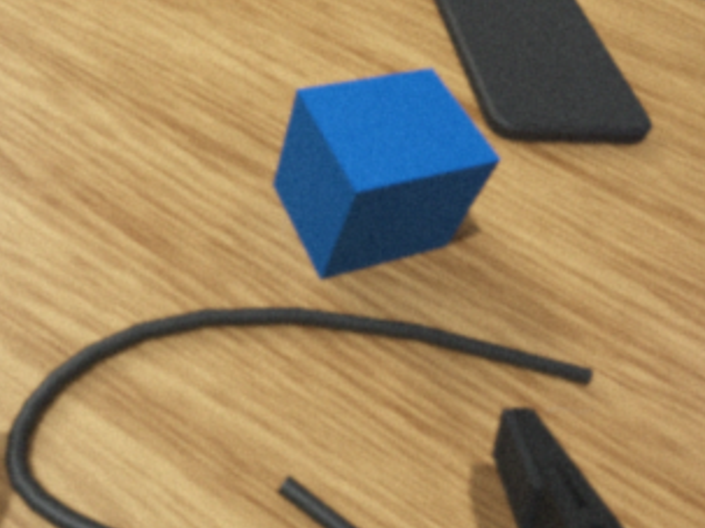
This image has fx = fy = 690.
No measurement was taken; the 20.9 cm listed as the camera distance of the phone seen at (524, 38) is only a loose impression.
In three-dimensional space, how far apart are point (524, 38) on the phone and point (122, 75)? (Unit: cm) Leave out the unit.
16.6
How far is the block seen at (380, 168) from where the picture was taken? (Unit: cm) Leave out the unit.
18.1
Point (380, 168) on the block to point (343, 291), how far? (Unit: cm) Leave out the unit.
4.4
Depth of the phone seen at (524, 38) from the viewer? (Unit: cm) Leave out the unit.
29.2
